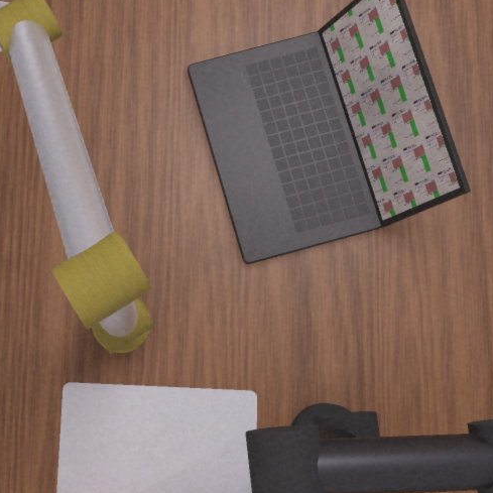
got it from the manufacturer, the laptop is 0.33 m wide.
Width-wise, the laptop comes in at 0.33 m.
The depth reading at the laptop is 1.36 m.
